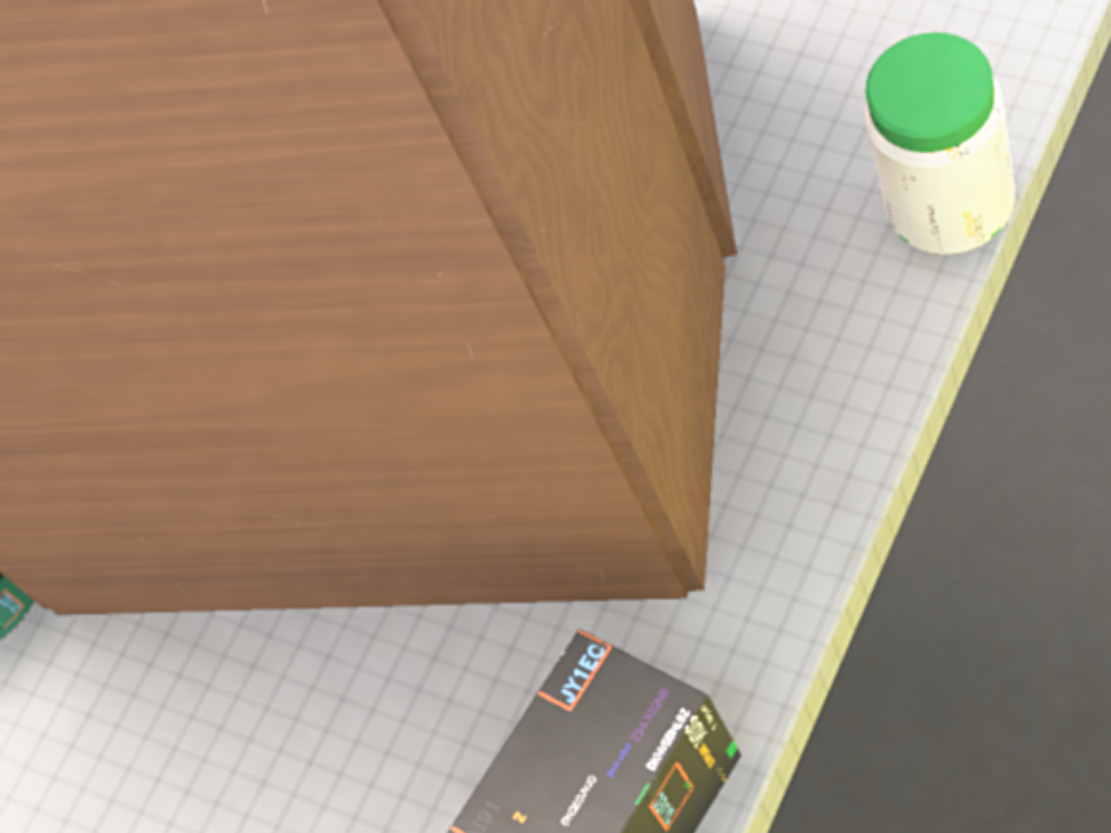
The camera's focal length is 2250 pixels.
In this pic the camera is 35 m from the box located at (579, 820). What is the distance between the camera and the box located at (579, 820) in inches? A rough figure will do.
35 m can't be right. It looks like about 35 inches.
